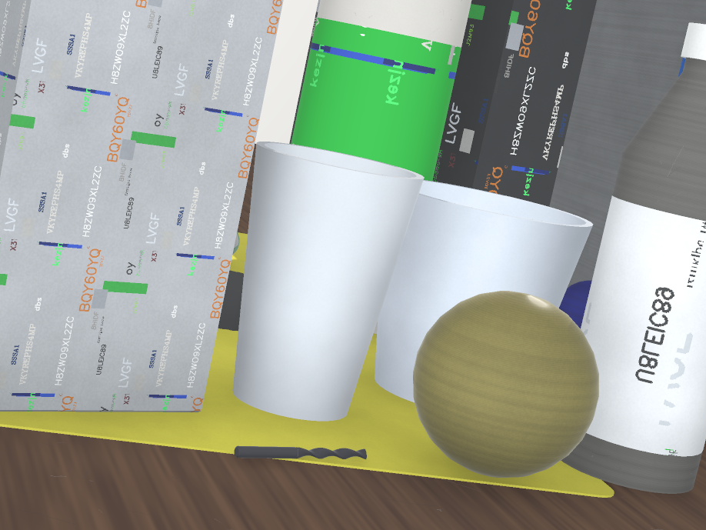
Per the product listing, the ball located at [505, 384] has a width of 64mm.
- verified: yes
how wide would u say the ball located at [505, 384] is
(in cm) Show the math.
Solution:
Physical size = 6.4 cm (as stated)
Answer: 6.4 cm
